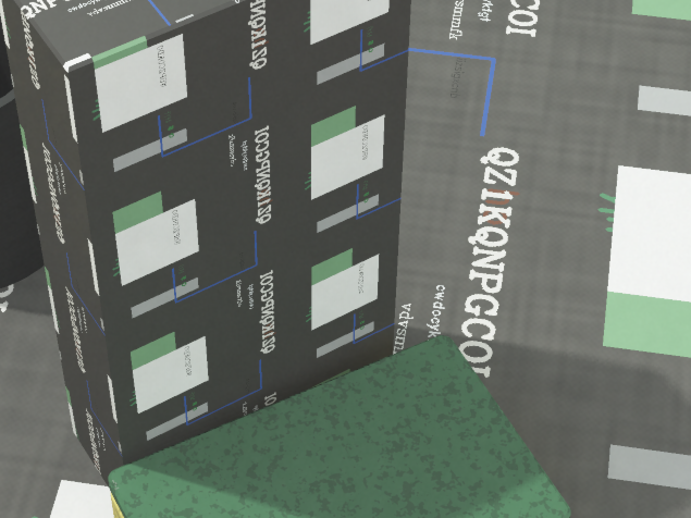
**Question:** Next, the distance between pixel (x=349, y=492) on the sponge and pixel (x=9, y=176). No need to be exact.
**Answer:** approx 15 centimetres

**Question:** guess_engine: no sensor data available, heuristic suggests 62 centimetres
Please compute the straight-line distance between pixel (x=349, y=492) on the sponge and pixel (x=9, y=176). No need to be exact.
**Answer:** Just about 15 centimetres.

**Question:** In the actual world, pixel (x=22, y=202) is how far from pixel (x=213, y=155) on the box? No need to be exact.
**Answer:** Around 15 centimetres, point to point.

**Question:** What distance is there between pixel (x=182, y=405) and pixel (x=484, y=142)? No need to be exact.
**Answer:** My estimate is 18 centimetres.

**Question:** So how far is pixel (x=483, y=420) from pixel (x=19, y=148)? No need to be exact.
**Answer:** Close to 16 centimetres.

